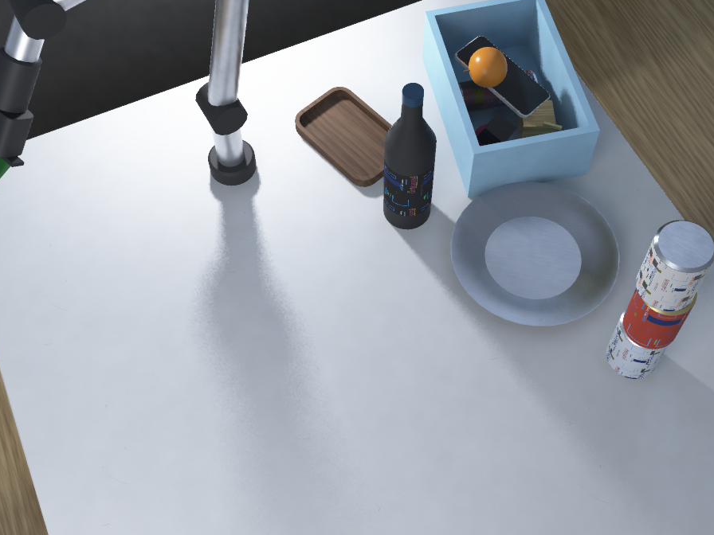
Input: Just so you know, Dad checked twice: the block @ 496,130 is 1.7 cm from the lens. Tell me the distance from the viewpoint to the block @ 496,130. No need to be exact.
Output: About 1.7 m, going by the photo. Is 1.7 cm a typo?
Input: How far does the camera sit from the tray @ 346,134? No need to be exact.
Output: ~1.8 m.
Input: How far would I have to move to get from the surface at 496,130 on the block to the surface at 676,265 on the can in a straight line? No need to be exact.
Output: ~0.5 m.
